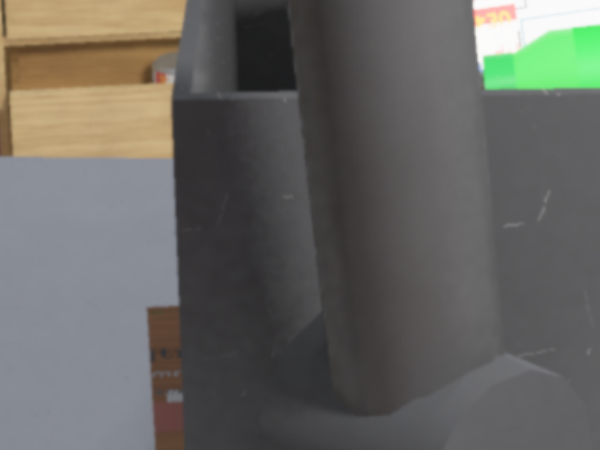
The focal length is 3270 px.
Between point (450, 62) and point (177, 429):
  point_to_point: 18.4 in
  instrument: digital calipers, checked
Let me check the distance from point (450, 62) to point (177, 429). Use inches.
18.4 in.
